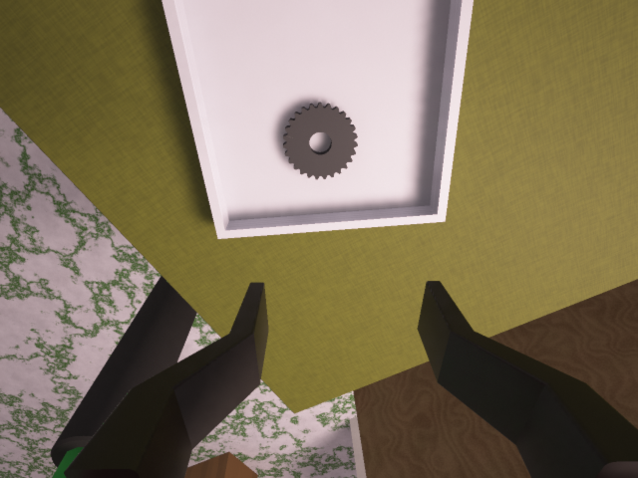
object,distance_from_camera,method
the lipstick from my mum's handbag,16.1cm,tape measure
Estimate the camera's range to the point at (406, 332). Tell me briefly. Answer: Somewhere near 33.6cm.
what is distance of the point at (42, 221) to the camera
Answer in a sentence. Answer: Its depth is about 118.9cm.
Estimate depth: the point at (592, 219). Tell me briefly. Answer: About 28.4cm.
